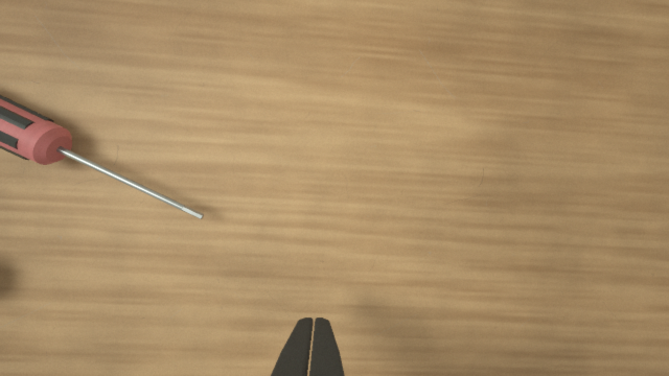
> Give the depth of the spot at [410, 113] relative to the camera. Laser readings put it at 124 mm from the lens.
124 mm.
